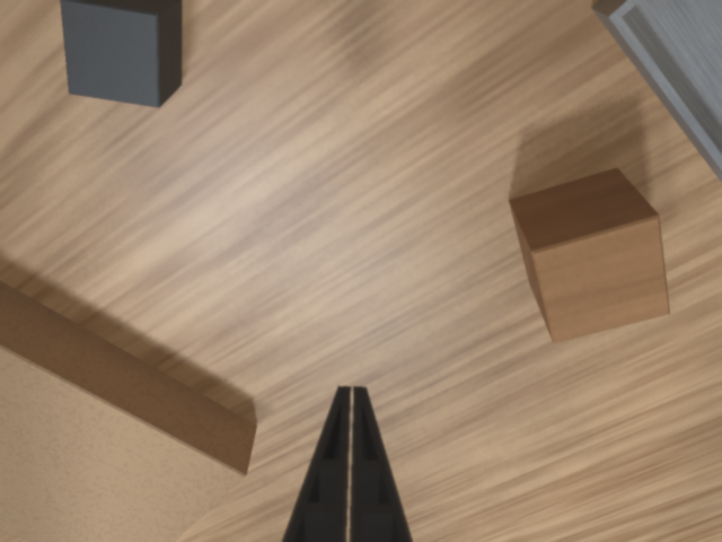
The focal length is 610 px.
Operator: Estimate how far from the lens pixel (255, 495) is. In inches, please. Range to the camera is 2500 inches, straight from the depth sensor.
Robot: It looks closer to 12.9 inches, so I'd double-check that 2500 inches.
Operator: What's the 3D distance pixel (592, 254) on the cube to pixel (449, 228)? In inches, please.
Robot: Looks like 2.3 inches.
